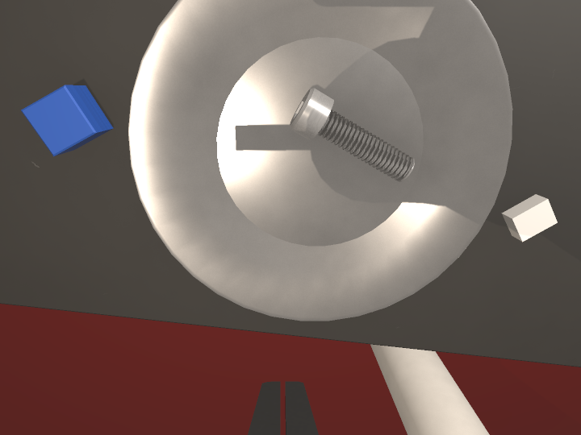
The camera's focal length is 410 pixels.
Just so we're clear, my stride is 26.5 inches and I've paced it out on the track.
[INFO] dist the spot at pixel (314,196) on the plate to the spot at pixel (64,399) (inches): 46.6
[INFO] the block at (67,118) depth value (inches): 10
